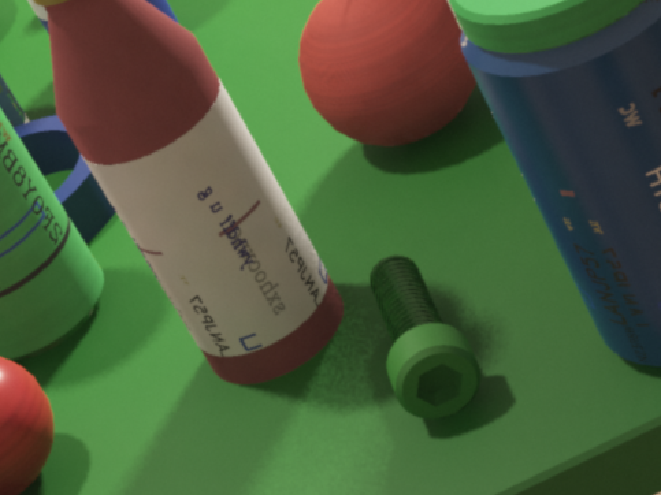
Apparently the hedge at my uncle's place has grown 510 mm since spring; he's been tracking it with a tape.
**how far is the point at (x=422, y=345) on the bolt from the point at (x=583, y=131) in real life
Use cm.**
Looks like 11.9 centimetres.

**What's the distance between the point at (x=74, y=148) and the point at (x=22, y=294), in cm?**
roughly 14.3 centimetres

